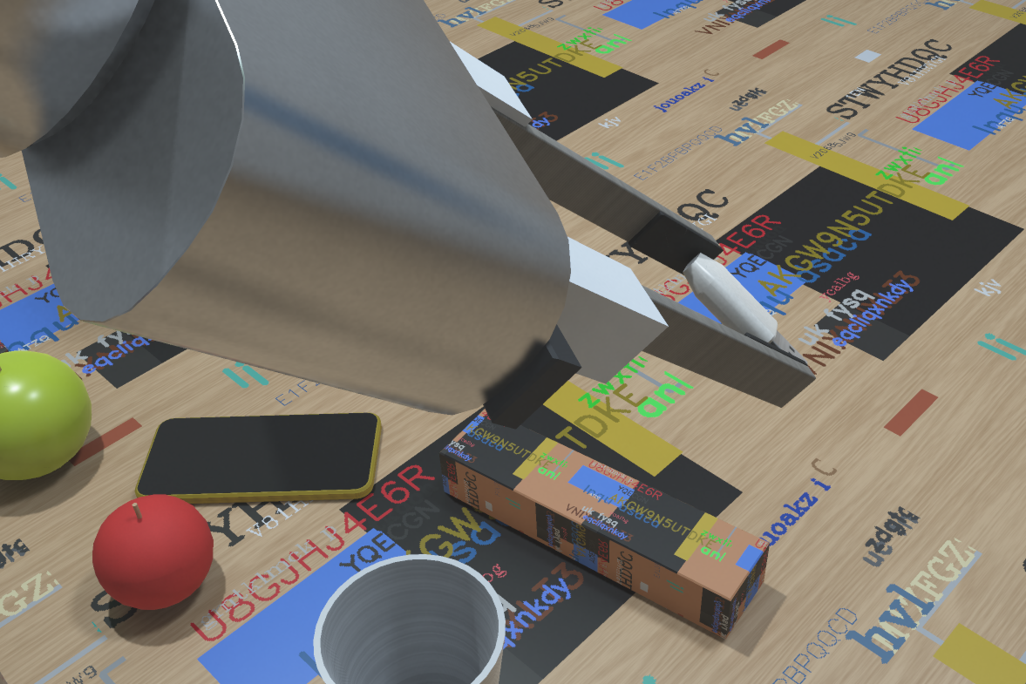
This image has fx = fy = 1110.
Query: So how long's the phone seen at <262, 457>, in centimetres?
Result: Roughly 14.5 cm
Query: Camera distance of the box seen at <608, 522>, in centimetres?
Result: Roughly 61.1 cm
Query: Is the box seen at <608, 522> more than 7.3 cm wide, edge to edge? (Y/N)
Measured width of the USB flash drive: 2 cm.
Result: N
